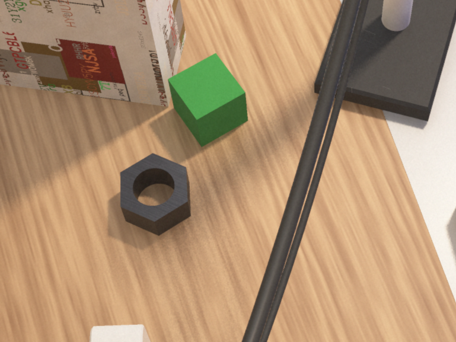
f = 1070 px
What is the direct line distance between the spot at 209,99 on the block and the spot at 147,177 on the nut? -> 6 cm
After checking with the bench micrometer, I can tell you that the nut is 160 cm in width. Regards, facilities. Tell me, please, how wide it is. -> Roughly 4 cm. The 160 cm figure must have the wrong number or unit.
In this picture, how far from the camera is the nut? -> 63 cm
